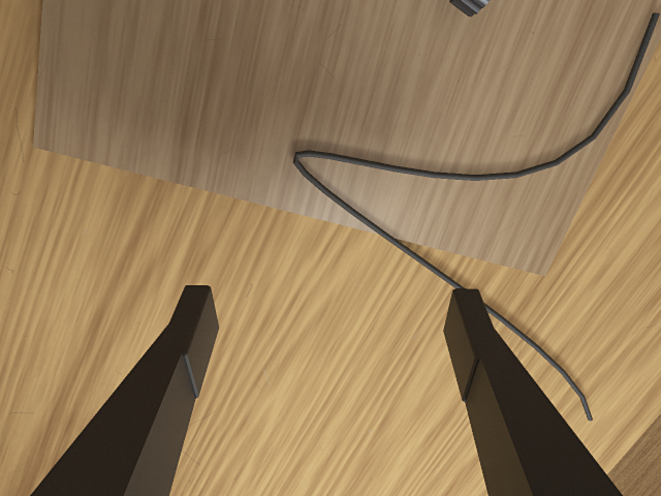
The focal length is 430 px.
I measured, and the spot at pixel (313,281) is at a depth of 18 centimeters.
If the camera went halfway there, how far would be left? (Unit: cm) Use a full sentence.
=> That would be 9 centimeters.
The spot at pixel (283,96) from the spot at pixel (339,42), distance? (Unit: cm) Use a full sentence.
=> The straight-line distance between the spot at pixel (283,96) and the spot at pixel (339,42) is 2.6 centimeters.
